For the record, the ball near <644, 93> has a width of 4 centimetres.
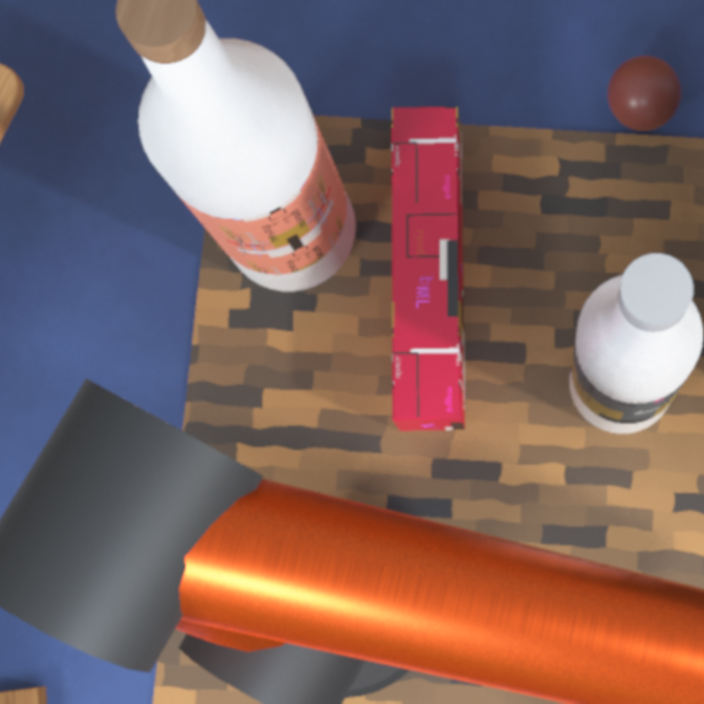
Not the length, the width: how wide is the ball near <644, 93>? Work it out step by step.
Real span ≈ 4.0 cm (given)
So the width is 4.0 cm.
